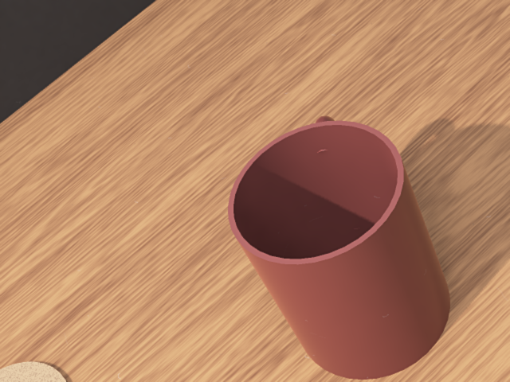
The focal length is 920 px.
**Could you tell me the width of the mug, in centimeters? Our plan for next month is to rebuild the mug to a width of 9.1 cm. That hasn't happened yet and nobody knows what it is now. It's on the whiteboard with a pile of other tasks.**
8.7 cm

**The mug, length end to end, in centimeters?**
14.2 cm

